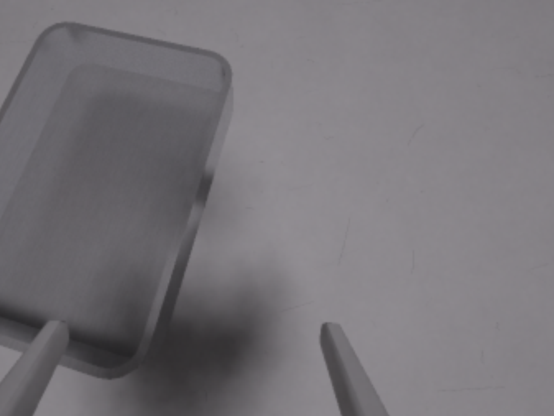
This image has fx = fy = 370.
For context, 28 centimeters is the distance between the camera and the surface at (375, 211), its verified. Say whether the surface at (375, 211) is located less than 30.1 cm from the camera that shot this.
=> yes
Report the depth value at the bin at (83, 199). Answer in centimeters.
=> approx. 25.7 cm
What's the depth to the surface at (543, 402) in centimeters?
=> approx. 26.1 cm
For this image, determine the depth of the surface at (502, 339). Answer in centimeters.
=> approx. 26.7 cm
